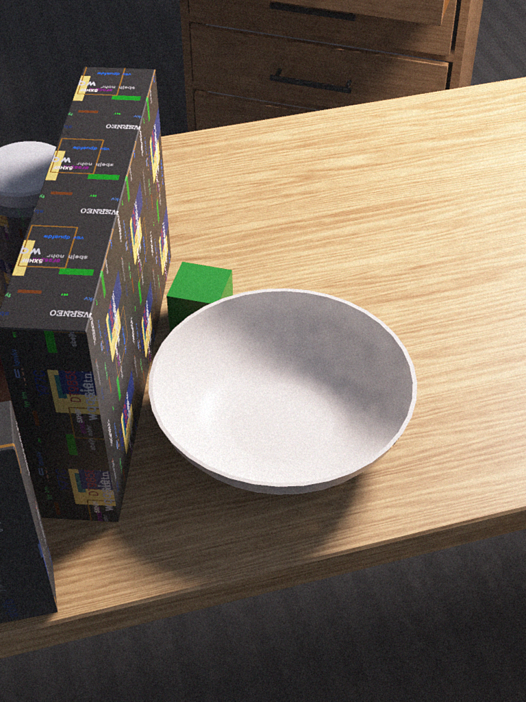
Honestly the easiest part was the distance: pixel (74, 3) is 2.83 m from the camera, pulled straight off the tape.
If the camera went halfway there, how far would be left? 1.415 m
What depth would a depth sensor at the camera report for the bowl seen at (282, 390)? about 0.907 m
